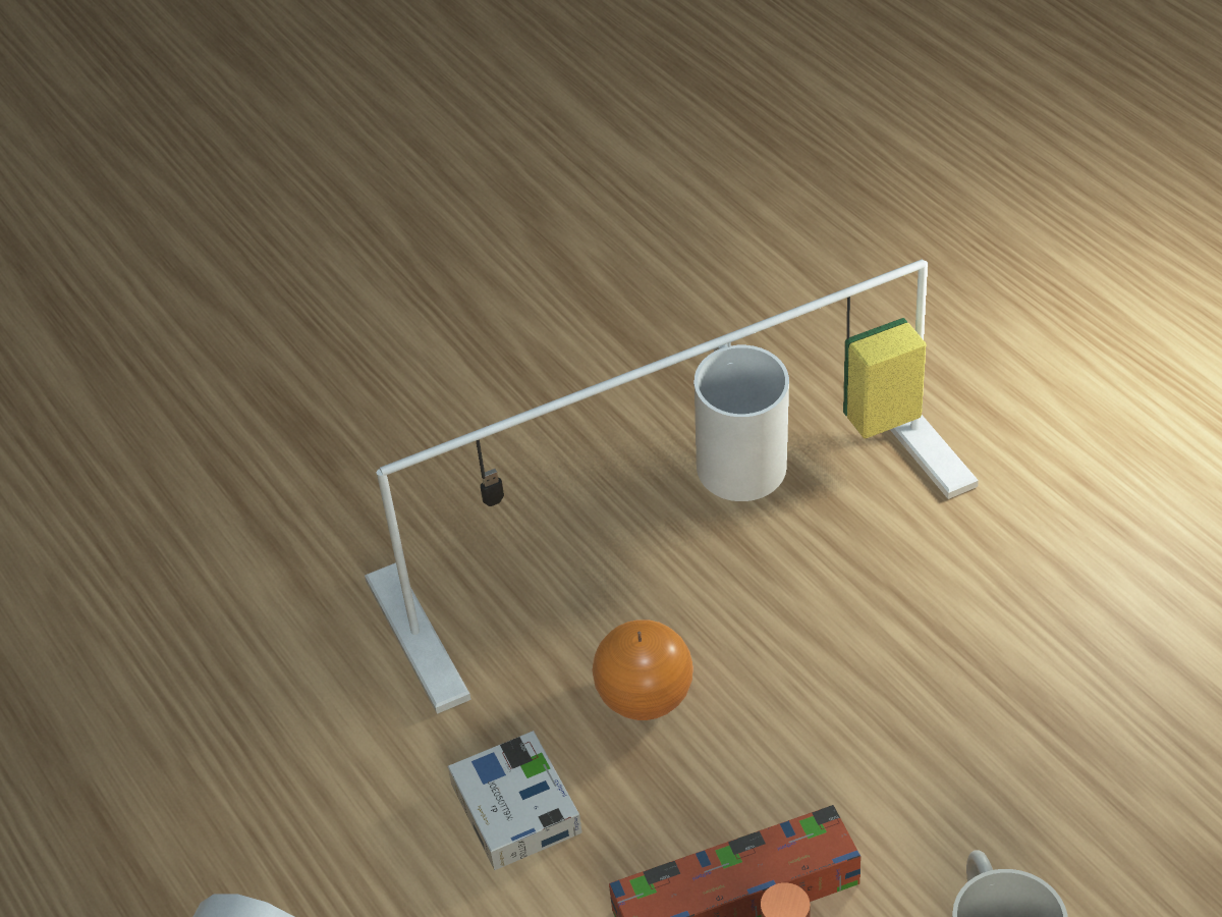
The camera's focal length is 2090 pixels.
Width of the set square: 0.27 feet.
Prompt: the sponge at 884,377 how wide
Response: ~0.2 feet

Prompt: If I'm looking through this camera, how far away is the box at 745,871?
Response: ~5 feet

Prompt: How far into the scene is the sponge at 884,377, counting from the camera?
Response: ~5.7 feet

